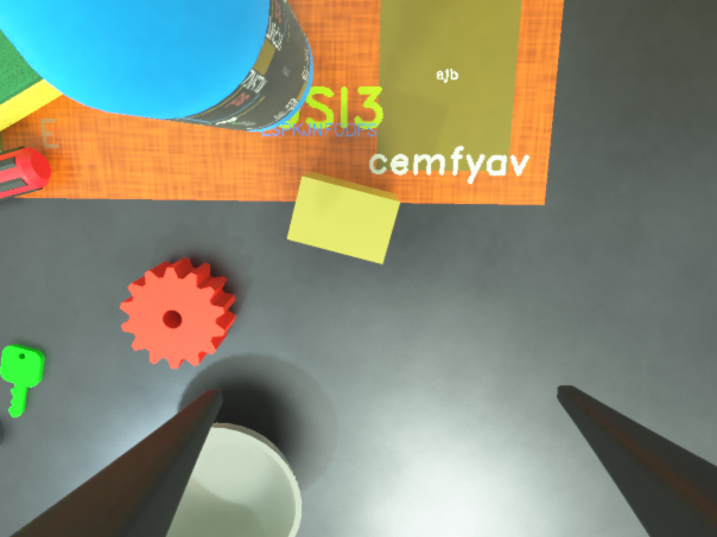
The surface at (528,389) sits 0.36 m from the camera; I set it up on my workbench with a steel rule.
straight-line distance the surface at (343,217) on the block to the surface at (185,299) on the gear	0.12 m
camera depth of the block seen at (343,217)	0.28 m
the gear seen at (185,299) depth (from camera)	0.32 m
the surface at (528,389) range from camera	0.36 m
